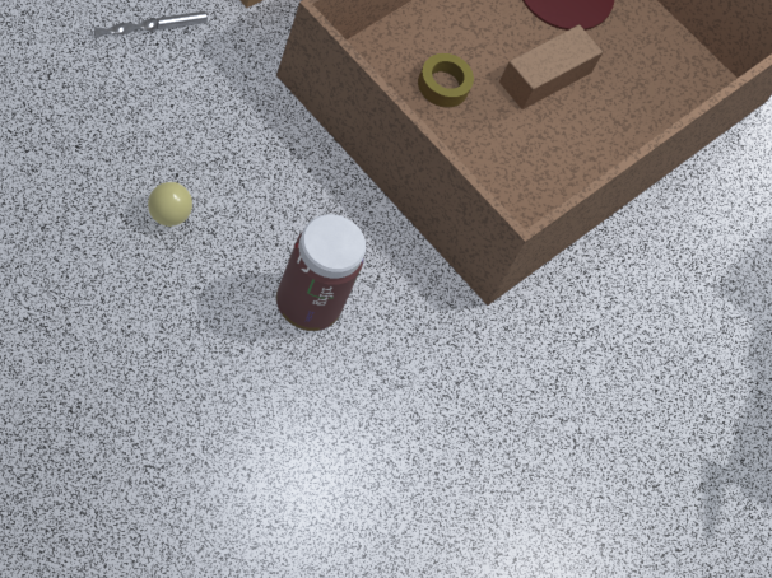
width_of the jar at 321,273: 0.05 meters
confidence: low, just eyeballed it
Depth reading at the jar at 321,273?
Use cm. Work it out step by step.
Physical size ≈ 5.8 cm
Endpoints: (289, 258), (352, 286)
Size in the image = √((352 - 289)² + (286 - 258)²) = 69 px
Focal length ≈ 1960 px
Distance from the camera = focal length × physical size / size in the image = 1960 × 5.8 / 69 = 164.8 cm
